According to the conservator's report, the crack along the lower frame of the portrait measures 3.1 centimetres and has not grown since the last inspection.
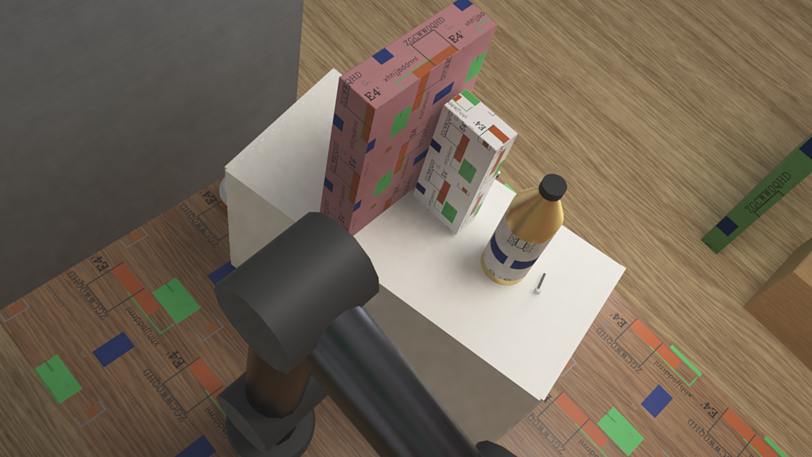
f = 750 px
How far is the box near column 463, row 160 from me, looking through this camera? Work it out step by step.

True span: about 9.2 cm
Opposite edges: (429, 146), (494, 178)
Span in the image = sqrt((494 - 429)^2 + (178 - 146)^2) = 72 px
Depth = focal length * true span / span in the image = 750 * 9.2 / 72 = 95.8 cm
